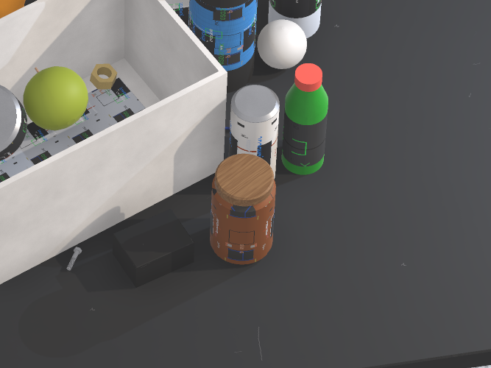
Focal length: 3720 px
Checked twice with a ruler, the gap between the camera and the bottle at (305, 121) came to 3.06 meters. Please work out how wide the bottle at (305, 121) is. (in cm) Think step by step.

Depth ≈ 306.0 cm, as given
Endpoints: (284, 117), (326, 120)
Span in pixels = sqrt((326 - 284)^2 + (120 - 117)^2) = 42 px
Actual span = depth * span in pixels / focal length = 306.0 * 42 / 3720 = 3.5 cm
